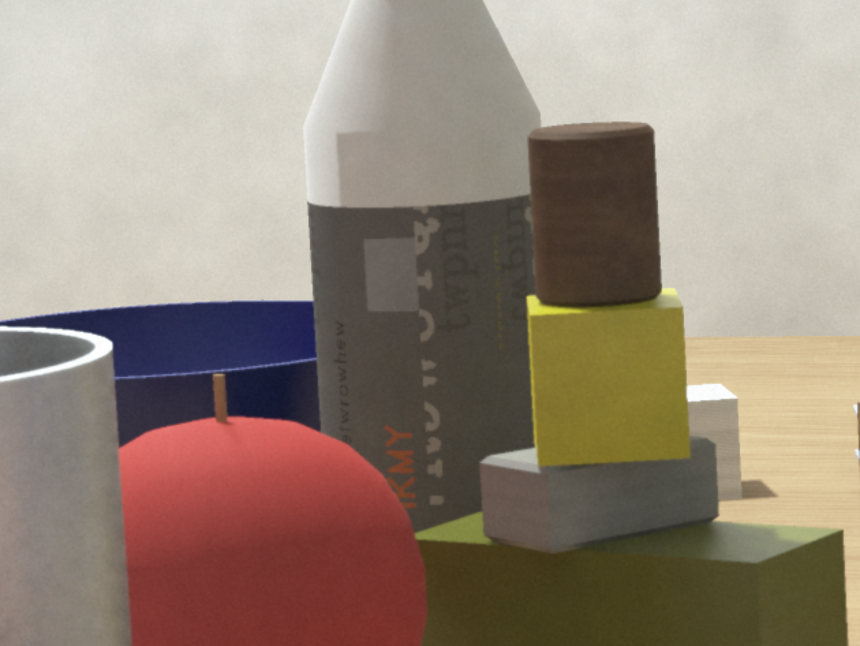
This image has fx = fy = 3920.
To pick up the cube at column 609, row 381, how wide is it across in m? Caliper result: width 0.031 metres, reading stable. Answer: The physical width of the cube at column 609, row 381 comes out to 0.031 metres.
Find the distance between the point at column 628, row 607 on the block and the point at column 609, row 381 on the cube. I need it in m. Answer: From the point at column 628, row 607 on the block to the point at column 609, row 381 on the cube it is 0.046 metres.
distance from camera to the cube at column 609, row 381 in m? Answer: The cube at column 609, row 381 sits 0.788 metres from the camera.
